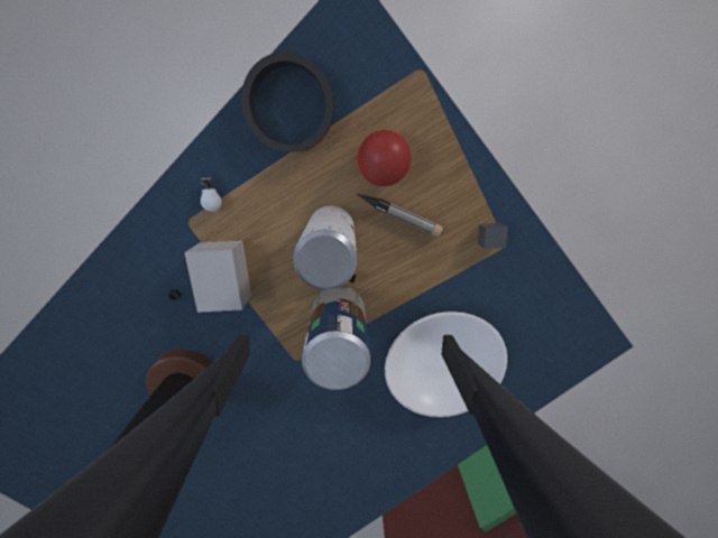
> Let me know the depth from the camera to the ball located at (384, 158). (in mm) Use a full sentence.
Relative to the camera, the ball located at (384, 158) sits at a depth of 334 mm.
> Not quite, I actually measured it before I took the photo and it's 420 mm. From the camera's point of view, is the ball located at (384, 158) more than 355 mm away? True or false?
true
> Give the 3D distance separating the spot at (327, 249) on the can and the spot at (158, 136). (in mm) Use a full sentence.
Measured point to point, the spot at (327, 249) on the can and the spot at (158, 136) are 1584 mm apart.
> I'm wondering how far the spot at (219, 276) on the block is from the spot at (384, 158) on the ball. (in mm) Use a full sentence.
The segment joining the spot at (384, 158) on the ball and the spot at (219, 276) on the block has a length of 274 mm.
